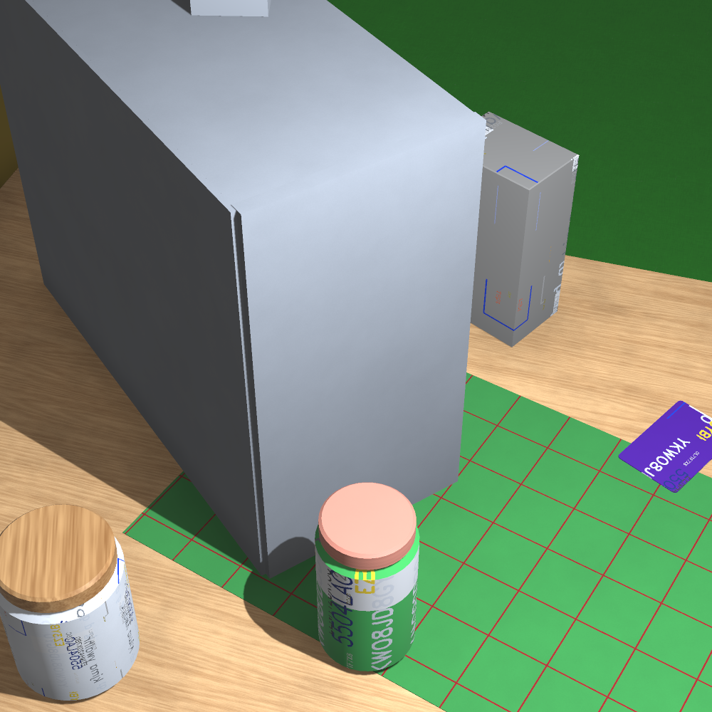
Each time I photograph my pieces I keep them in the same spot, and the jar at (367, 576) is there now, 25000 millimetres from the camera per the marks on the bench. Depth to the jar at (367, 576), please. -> Roughly 790 millimetres. The 25000 millimetres figure must have the wrong number or unit.
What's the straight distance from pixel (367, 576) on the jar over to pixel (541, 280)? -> 375 millimetres
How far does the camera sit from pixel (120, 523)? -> 957 millimetres
